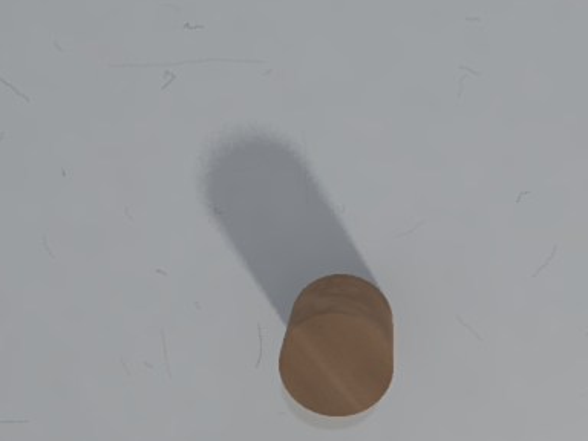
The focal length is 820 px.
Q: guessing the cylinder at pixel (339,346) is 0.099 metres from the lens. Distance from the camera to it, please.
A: Roughly 0.214 metres.
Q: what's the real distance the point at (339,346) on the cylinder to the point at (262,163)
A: Roughly 0.056 metres.
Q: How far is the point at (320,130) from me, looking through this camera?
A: Roughly 0.225 metres.
